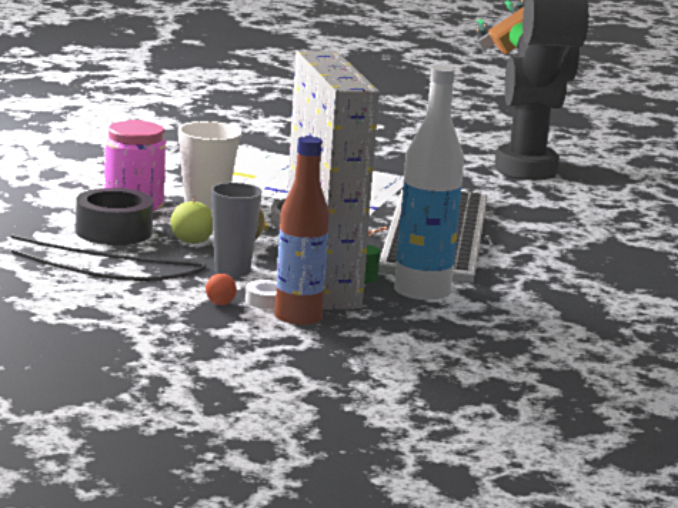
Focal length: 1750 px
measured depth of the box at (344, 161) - 2.2 m
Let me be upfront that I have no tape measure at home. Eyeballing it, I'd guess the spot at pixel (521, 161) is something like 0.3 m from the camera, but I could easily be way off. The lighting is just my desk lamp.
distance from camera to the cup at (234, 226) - 2.3 m
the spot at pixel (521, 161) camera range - 2.8 m
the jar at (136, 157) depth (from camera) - 2.5 m
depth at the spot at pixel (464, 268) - 2.4 m
